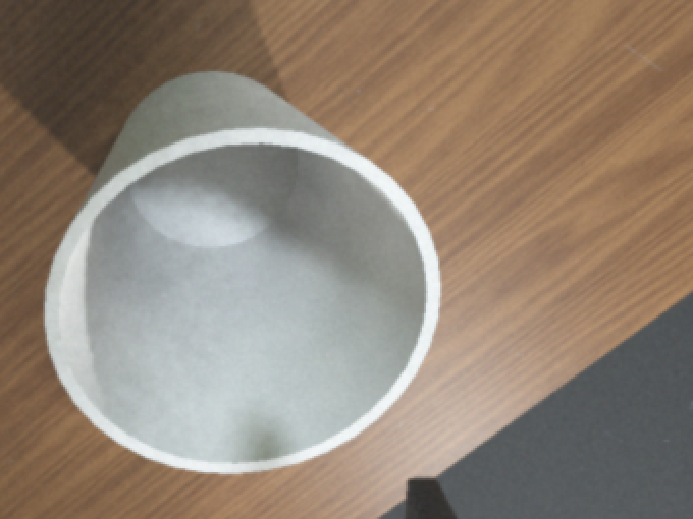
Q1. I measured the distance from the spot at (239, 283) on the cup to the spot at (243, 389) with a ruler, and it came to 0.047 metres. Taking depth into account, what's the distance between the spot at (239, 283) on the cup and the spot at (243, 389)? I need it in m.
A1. The 3D distance between the spot at (239, 283) on the cup and the spot at (243, 389) comes to 0.047 metres.

